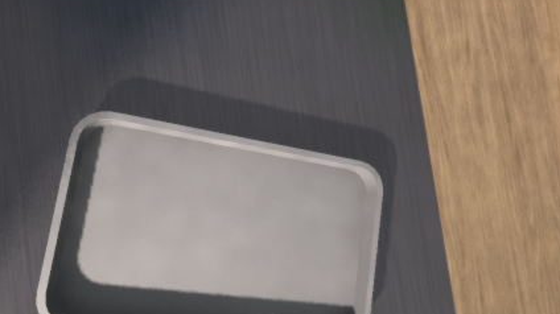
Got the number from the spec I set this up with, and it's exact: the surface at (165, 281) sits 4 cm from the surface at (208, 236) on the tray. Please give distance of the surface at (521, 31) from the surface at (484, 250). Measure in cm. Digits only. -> 89
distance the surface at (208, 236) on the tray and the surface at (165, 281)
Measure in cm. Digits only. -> 4
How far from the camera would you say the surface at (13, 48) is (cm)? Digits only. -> 23.5
